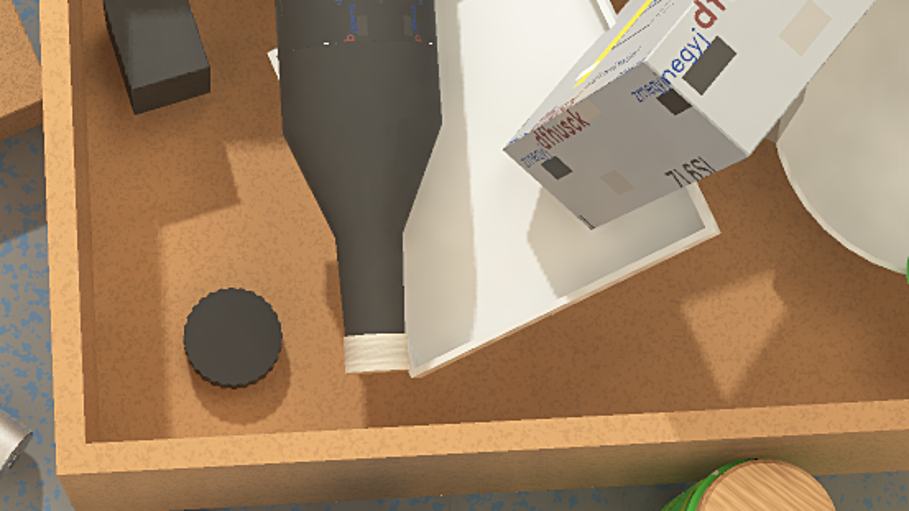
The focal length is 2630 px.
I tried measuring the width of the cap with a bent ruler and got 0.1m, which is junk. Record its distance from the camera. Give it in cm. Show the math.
Real size ~ 5.0 cm
Endpoints: (183, 338), (281, 338)
Size in pixels = 281 - 183 = 98 px
Depth = focal length * real size / size in pixels = 2630 * 5.0 / 98 = 134.2 cm
